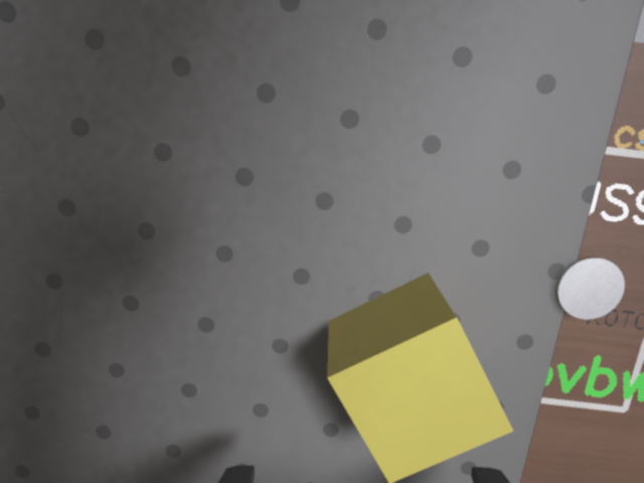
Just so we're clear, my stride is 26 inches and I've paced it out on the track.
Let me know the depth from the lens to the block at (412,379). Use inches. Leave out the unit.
5
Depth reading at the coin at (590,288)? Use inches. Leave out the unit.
6.1
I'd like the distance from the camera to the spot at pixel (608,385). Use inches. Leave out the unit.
6.6
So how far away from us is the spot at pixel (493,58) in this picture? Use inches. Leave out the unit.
5.6
